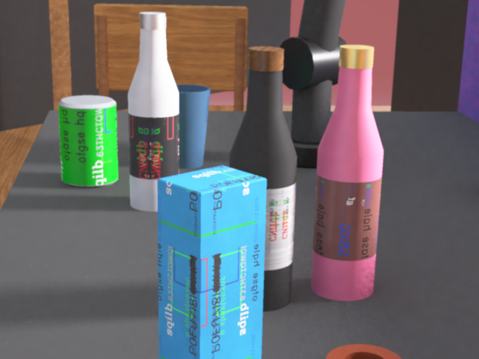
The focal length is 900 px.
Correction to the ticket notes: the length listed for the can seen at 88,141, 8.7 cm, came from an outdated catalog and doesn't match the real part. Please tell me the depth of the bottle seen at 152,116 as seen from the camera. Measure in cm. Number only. 104.5
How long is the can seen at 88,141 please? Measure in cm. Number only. 11.9
